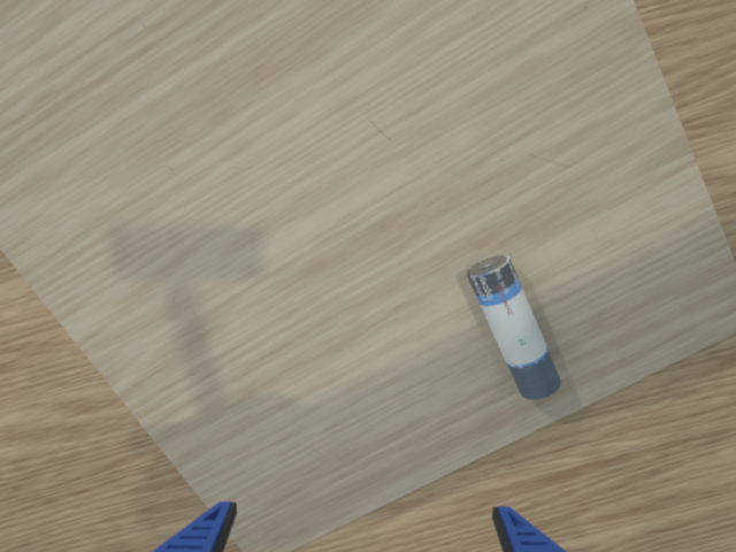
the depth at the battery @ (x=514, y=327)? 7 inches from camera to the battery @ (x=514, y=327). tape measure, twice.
7 inches

